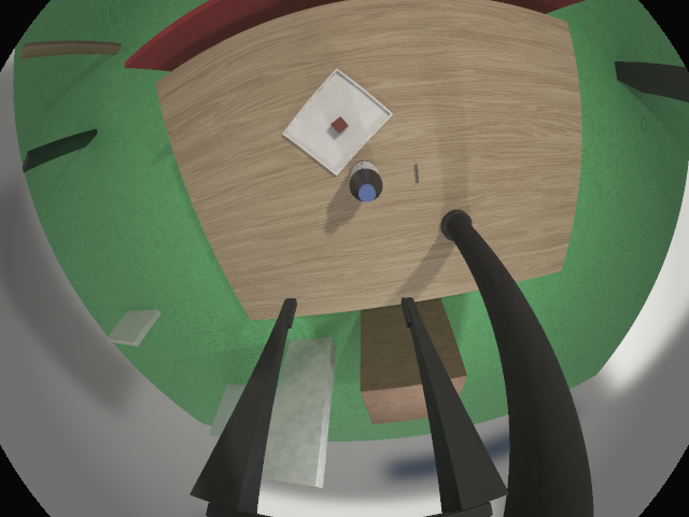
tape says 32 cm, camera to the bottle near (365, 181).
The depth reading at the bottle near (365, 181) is 32 cm.
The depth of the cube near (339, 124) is 36 cm.
